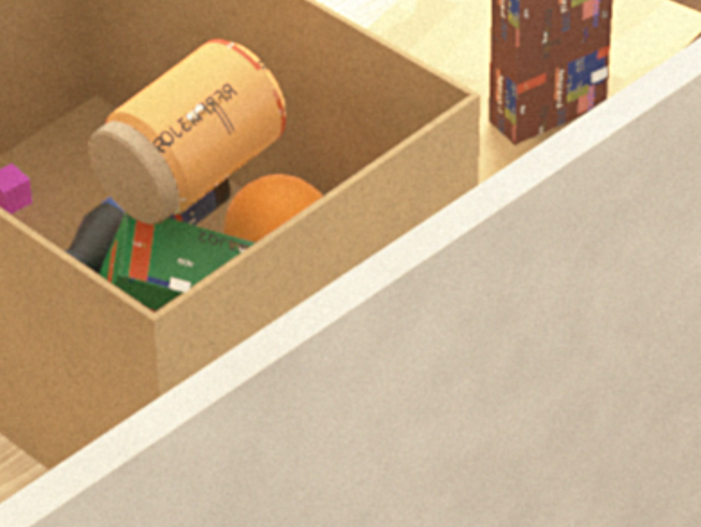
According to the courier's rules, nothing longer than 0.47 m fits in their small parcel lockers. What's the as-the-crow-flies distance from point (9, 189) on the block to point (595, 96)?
around 0.46 m
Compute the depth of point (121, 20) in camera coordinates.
around 2.24 m
